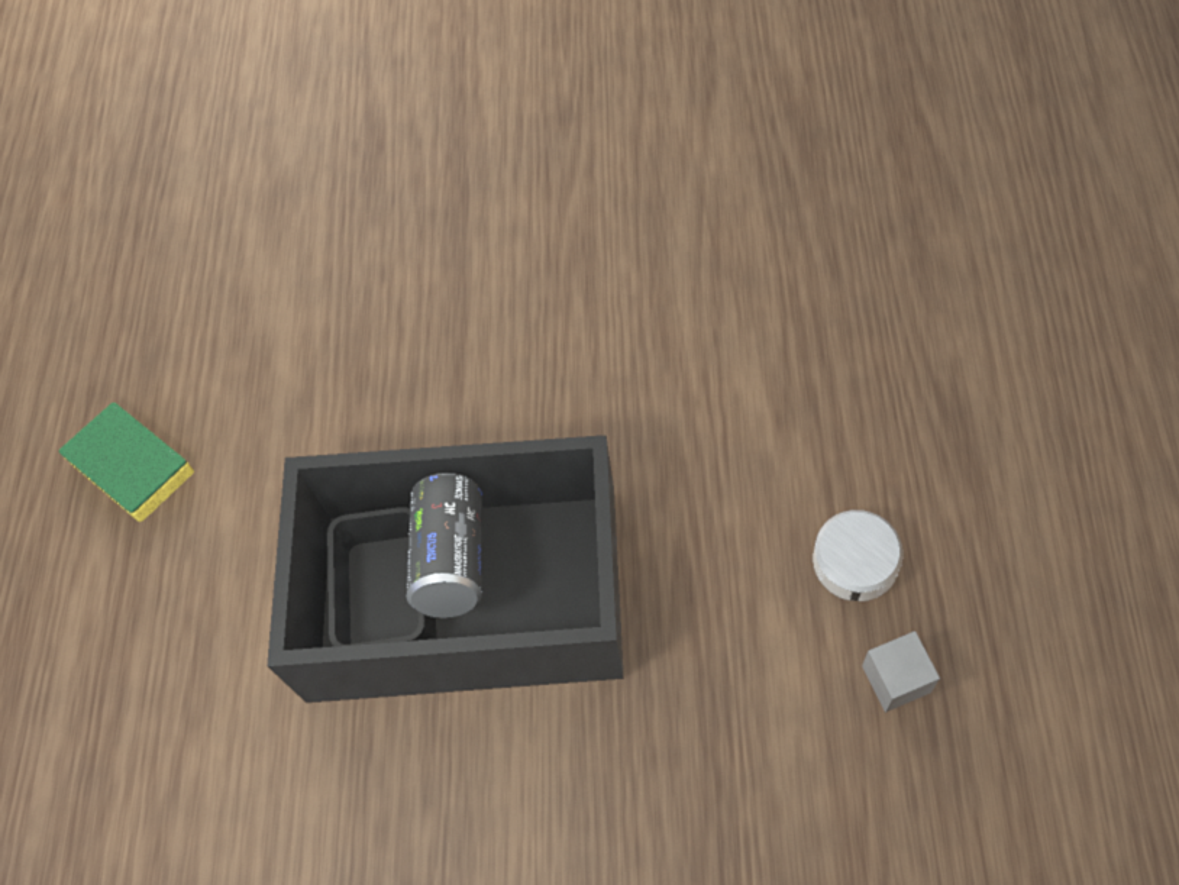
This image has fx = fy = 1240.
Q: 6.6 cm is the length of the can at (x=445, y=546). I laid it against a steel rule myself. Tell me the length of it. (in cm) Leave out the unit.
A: 6.6
